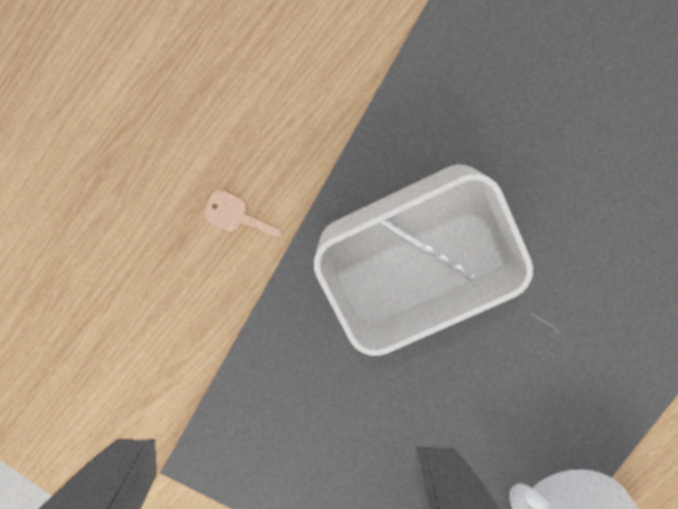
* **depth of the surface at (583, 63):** 36.1 cm
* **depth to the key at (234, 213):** 38.9 cm
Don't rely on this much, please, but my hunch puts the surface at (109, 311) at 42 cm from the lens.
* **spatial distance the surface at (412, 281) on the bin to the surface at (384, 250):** 2.8 cm
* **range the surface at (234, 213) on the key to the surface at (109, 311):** 11.3 cm
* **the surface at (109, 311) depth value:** 41.3 cm
